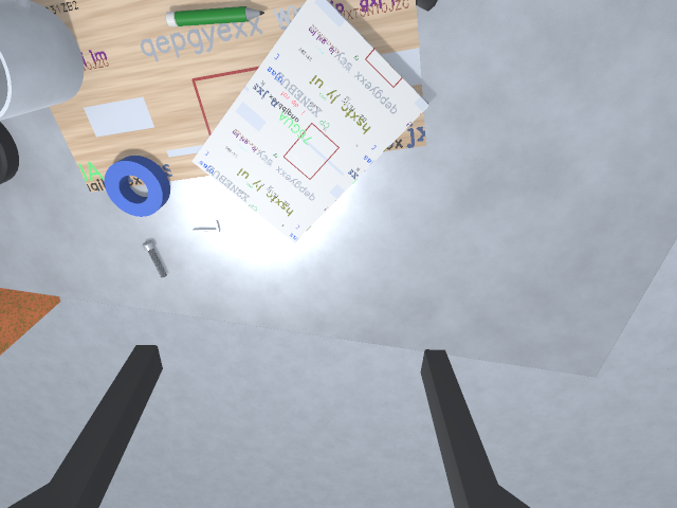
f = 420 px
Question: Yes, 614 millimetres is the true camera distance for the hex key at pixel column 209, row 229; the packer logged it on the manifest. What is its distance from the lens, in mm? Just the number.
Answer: 614

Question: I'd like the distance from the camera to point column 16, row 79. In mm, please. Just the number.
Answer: 426

